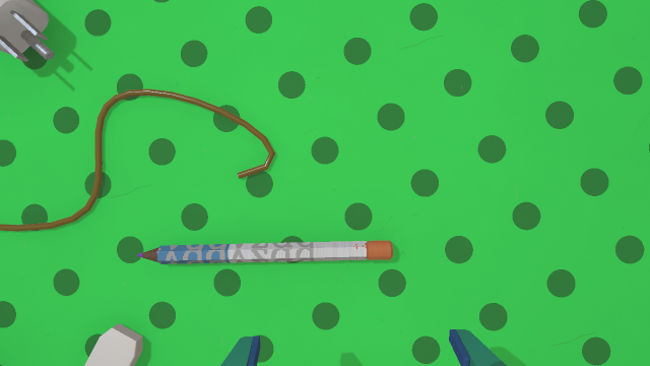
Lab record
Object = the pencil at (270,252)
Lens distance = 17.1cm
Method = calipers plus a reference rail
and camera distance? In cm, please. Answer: 17.1cm
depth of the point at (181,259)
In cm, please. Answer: 17.2cm
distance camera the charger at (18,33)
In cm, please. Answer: 17.1cm
